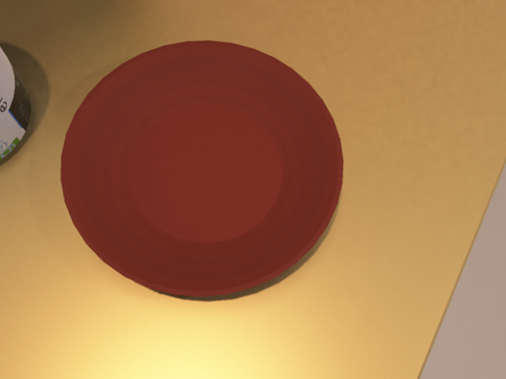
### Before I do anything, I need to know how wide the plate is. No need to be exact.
6 inches

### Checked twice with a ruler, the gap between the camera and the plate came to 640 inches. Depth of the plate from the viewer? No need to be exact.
It looks closer to 14 inches, so I'd double-check that 640 inches.

